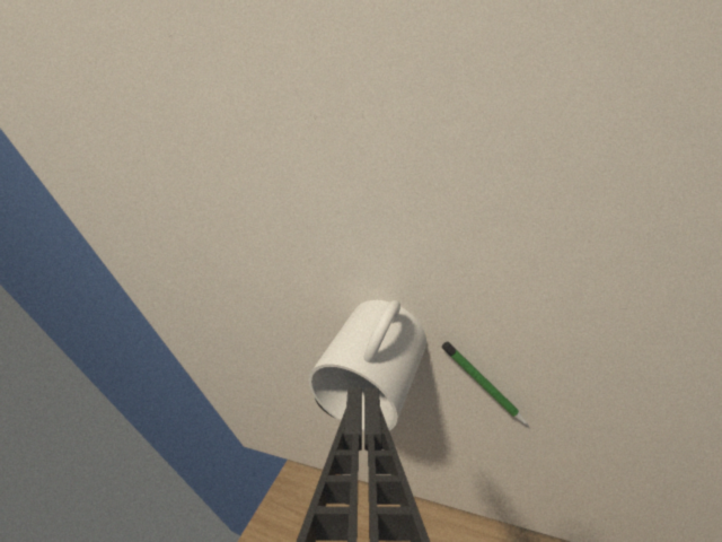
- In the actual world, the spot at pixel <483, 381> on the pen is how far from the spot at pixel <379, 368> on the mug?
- 12.1 cm
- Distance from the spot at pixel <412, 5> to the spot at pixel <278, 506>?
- 93.1 cm
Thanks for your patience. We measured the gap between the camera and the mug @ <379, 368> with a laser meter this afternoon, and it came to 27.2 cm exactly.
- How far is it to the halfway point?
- 13.6 cm
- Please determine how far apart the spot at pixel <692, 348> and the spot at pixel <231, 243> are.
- 42.3 cm
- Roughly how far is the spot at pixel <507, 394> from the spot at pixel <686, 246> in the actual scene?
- 19.6 cm
